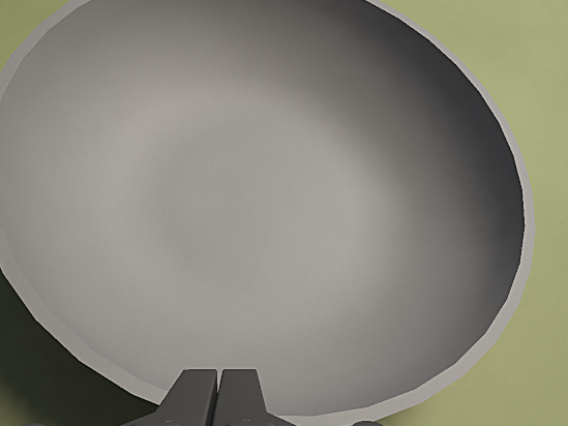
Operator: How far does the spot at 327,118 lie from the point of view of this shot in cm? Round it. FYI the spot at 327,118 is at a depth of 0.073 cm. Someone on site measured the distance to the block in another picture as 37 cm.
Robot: About 20 cm, going by the photo. Is 0.073 cm a typo?
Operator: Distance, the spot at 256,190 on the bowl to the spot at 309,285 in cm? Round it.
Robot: approximately 3 cm
